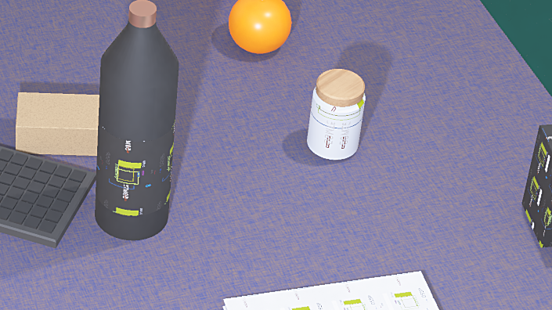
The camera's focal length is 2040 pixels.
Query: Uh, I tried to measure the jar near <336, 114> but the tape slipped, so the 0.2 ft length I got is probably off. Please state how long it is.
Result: 0.4 ft.
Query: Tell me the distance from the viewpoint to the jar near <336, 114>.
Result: 8.1 ft.
